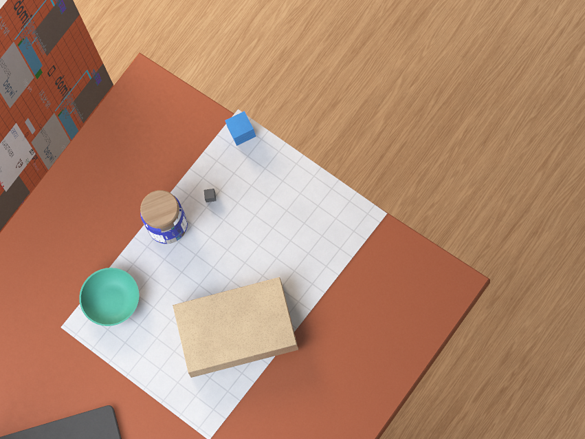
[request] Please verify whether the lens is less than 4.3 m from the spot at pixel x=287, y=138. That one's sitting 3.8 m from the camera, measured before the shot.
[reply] Yes
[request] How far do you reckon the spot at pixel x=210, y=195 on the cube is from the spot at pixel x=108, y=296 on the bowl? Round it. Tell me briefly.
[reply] It comes to 0.2 m.
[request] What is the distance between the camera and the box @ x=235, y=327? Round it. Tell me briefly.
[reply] That's 3 m.
